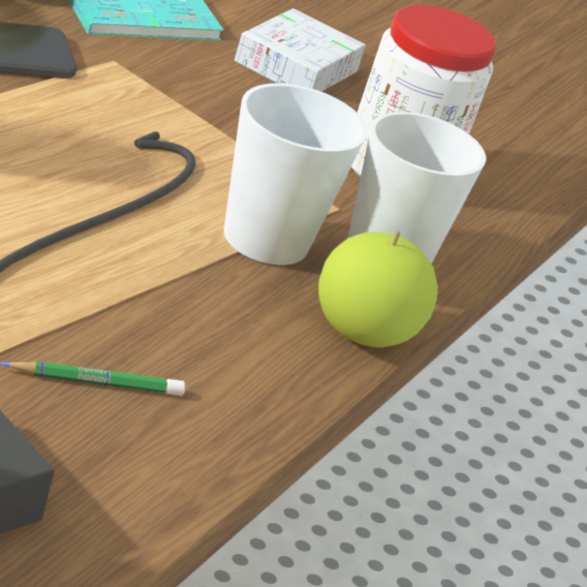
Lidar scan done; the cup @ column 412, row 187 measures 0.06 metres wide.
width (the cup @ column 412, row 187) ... 0.06 metres
